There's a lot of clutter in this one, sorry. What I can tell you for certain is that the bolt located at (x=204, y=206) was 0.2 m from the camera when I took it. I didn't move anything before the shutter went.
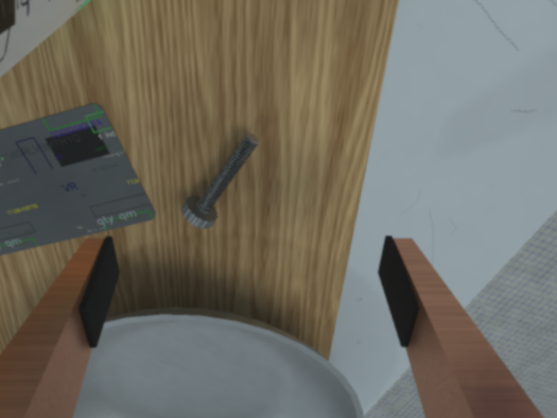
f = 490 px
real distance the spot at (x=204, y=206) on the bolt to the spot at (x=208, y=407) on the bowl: 0.15 m
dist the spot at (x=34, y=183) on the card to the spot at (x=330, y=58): 0.13 m
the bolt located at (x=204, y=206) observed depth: 0.2 m
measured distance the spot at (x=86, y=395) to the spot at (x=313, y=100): 0.21 m
